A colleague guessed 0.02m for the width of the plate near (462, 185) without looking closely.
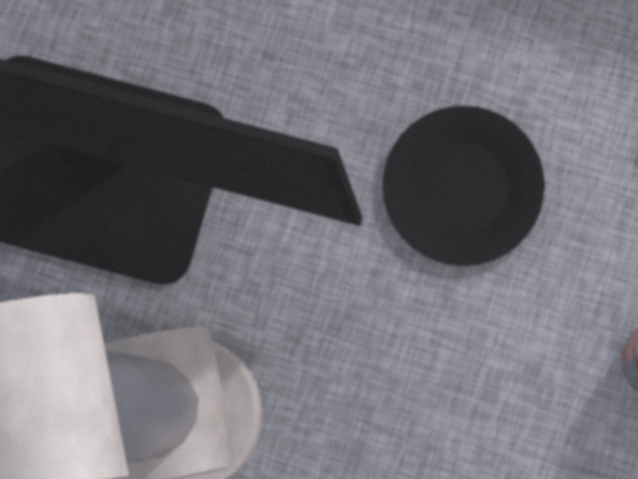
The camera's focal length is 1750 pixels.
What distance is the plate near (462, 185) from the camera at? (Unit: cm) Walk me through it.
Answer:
Actual span ≈ 14.5 cm
Opposite edges: (383, 185), (544, 185)
Span in pixels = 544 − 383 = 161 px
Depth = focal length × actual span / span in pixels = 1750 × 14.5 / 161 = 157.6 cm
